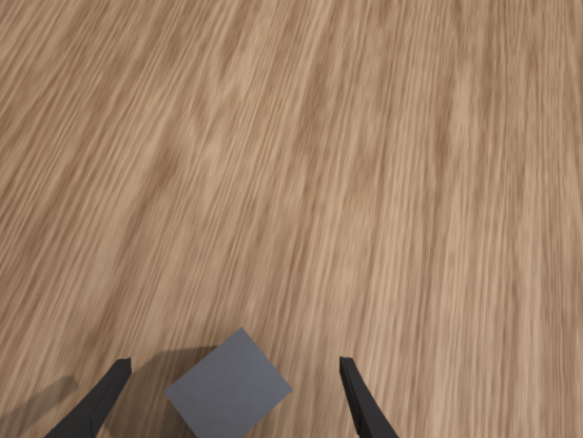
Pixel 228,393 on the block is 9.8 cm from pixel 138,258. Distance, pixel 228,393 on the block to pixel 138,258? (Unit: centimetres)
From what you told me, 9.8 cm.
